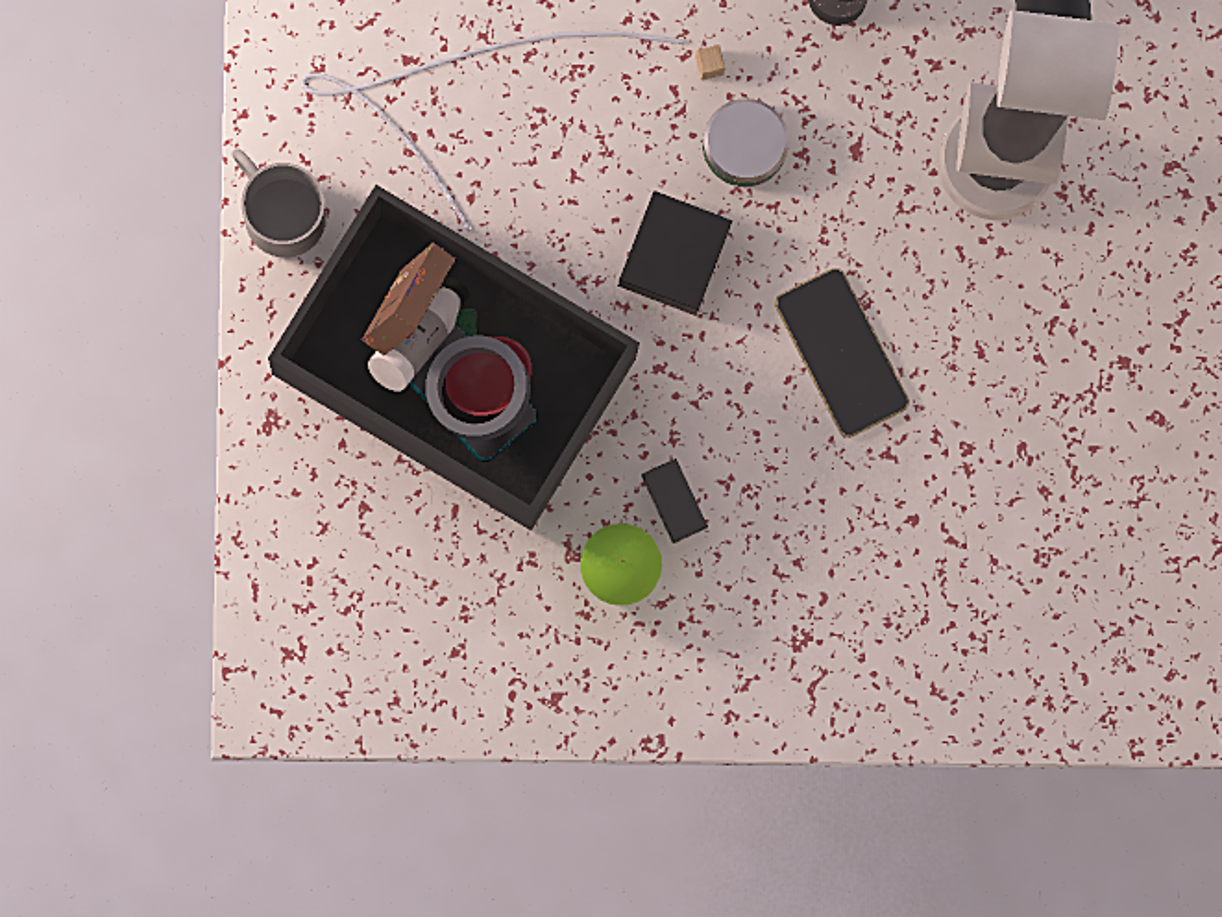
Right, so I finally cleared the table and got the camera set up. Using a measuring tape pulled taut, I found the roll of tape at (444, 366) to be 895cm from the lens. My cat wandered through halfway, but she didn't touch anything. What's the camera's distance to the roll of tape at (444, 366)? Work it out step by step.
Depth = 895.0 cm, as given
Answer: 895.0 cm
